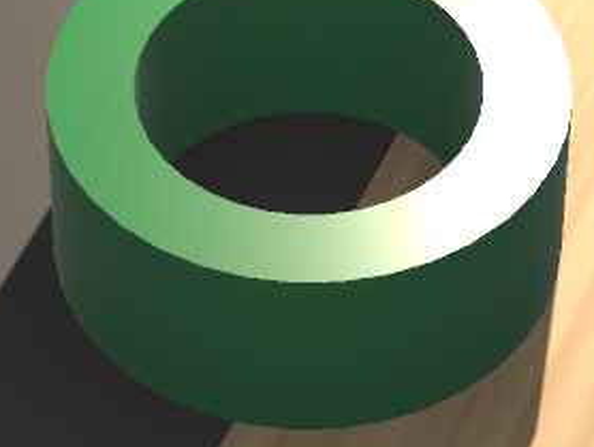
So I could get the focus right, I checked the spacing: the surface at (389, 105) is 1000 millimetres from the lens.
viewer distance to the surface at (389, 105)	1000 millimetres
